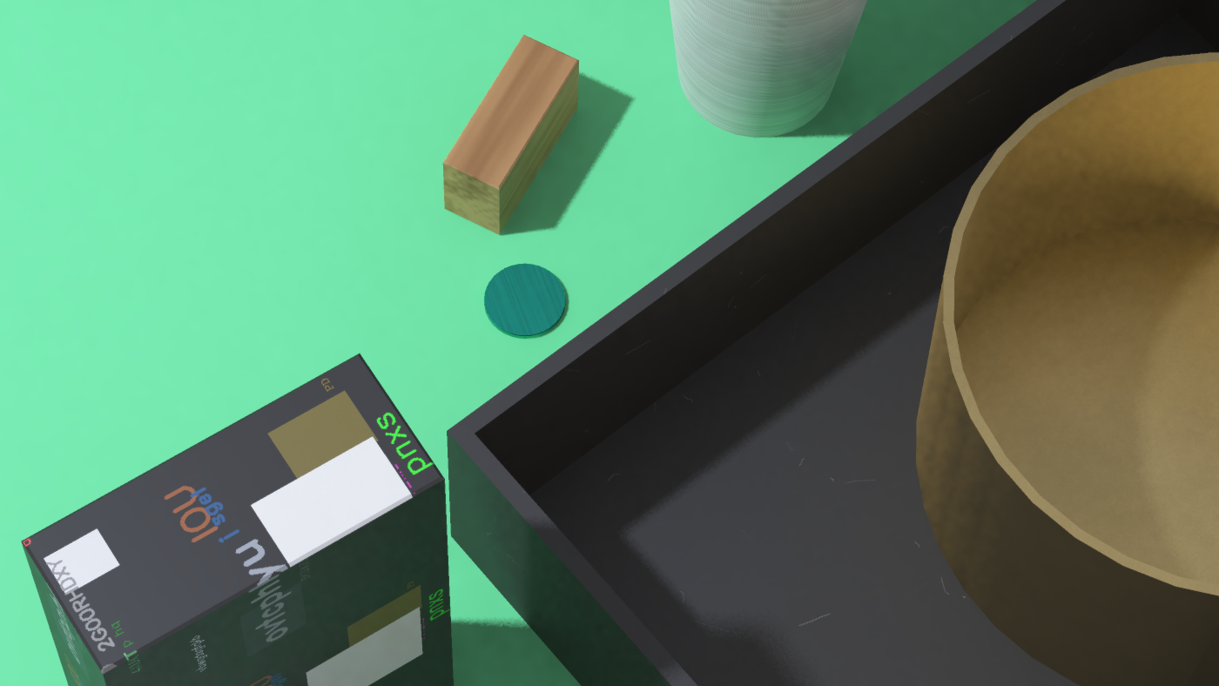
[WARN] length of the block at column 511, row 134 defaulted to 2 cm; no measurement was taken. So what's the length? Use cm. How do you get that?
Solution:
Distance from the camera ≈ 106.4 cm
Edges: (460, 216), (561, 52)
Size in the image = √((561 − 460)² + (216 − 52)²) = 193 px
Focal length ≈ 3440 px
Physical size = distance from the camera × size in the image / focal length = 106.4 × 193 / 3440 = 6.0 cm
